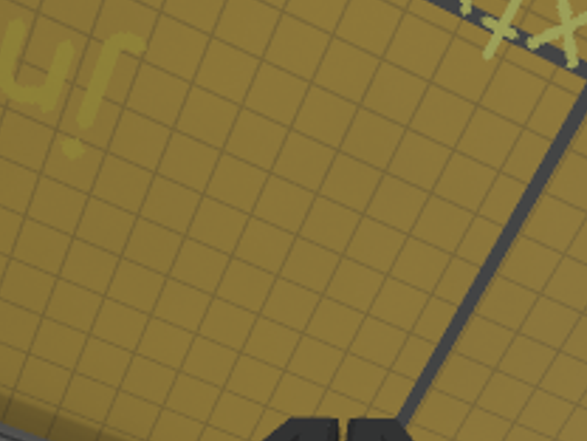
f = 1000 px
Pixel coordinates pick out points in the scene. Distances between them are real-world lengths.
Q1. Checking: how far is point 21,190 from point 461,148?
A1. Approximately 7.3 centimetres

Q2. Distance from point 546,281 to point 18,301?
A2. Approximately 9.2 centimetres

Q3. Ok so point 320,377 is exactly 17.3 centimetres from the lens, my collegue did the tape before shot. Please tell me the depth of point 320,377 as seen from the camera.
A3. 17.3 centimetres

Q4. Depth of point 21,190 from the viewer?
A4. Approximately 16.6 centimetres

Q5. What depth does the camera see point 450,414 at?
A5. Approximately 17.3 centimetres

